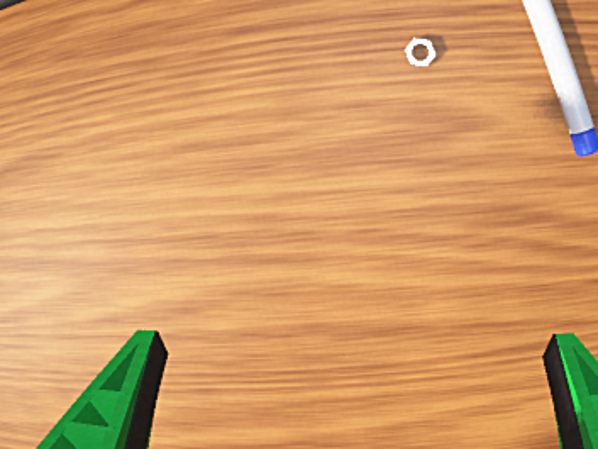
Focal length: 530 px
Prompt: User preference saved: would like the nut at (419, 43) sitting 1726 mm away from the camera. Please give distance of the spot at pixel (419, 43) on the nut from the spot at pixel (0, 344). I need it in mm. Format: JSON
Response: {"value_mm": 249}

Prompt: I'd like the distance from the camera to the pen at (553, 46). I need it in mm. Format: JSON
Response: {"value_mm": 168}

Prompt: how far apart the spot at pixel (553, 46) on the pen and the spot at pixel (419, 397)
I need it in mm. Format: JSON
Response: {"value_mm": 153}

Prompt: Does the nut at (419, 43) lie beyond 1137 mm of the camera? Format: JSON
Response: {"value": false}

